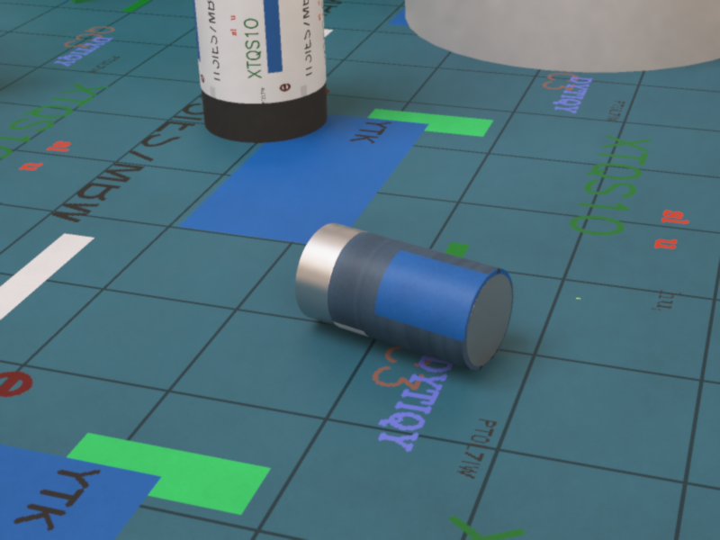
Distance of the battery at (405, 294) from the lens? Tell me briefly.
The distance from the camera to the battery at (405, 294) is 29.3 cm.

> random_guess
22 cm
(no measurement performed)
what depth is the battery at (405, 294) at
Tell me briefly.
The z-distance from the camera to the battery at (405, 294) is 29.3 cm.

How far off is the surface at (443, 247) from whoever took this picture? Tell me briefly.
In camera coordinates, the surface at (443, 247) has a depth of 35.8 cm.

